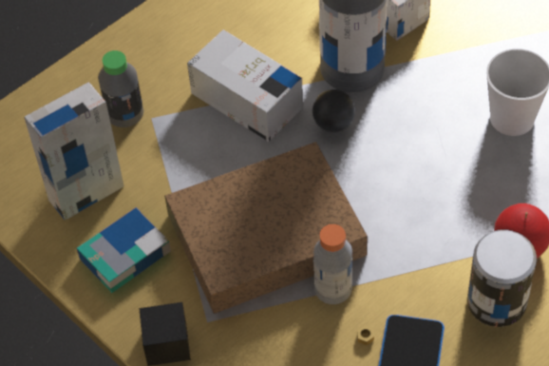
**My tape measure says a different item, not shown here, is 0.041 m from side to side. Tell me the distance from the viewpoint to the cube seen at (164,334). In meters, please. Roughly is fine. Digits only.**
1.7

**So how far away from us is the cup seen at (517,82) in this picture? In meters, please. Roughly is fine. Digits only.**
1.9

